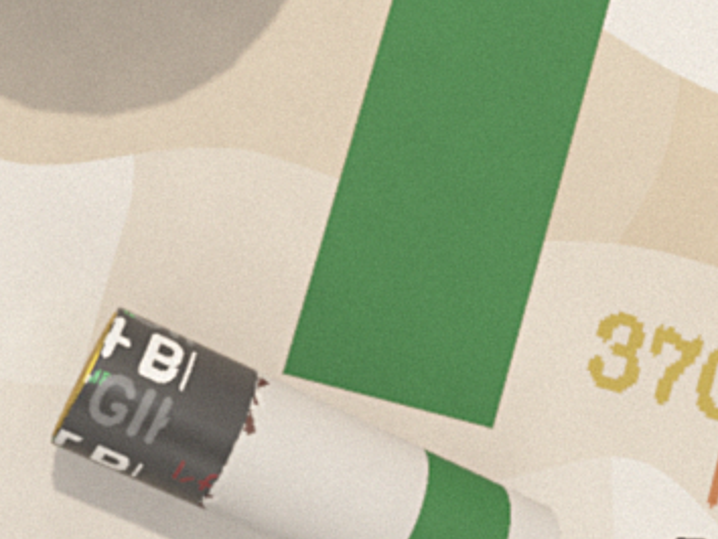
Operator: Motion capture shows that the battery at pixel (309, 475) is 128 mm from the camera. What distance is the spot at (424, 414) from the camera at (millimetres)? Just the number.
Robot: 150
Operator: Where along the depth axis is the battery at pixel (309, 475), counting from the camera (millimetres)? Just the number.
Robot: 128
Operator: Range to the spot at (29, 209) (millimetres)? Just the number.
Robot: 136
